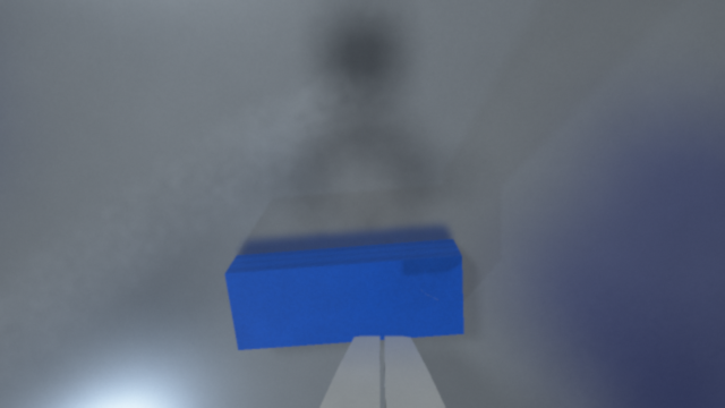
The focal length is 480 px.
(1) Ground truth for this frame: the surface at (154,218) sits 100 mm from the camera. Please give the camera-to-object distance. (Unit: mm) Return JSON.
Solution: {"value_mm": 100}
